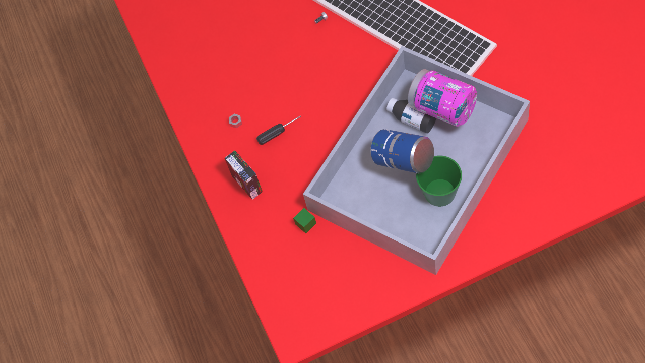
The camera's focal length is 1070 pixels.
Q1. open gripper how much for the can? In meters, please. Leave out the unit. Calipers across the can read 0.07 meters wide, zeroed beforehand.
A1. 0.07

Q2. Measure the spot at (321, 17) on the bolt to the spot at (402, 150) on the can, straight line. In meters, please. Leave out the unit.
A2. 0.47

